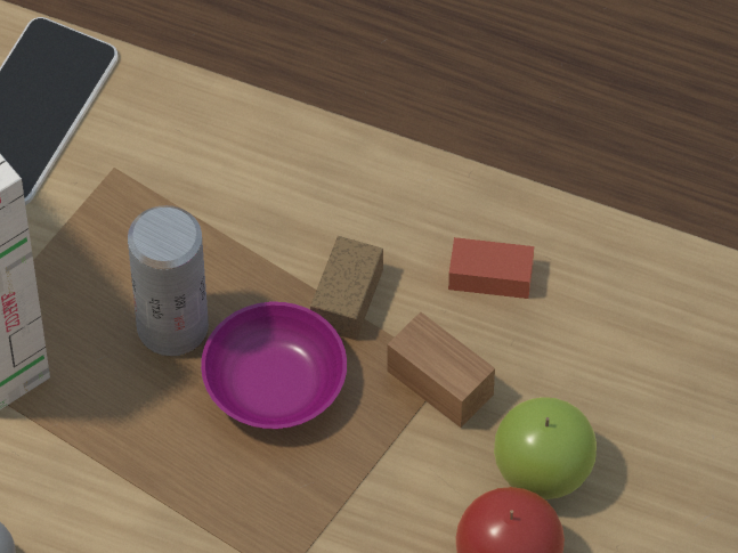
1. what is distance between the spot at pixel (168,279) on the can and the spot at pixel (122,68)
0.3 m
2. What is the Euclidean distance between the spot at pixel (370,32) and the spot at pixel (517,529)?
1.2 m
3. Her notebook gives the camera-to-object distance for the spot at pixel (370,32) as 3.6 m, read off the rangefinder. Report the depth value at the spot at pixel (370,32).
3.6 m
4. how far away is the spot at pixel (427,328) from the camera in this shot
2.7 m
